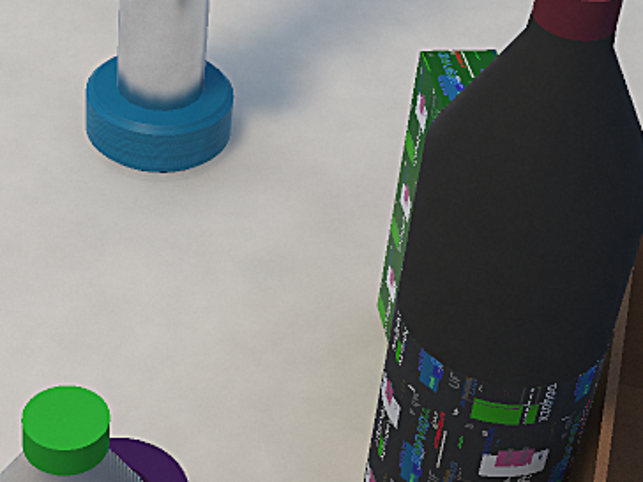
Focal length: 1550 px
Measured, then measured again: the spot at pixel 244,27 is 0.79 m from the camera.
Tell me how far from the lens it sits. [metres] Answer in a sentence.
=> The spot at pixel 244,27 sits 0.79 m from the camera.
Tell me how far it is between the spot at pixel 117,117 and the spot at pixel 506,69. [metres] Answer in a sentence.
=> The segment joining the spot at pixel 117,117 and the spot at pixel 506,69 has a length of 0.301 m.
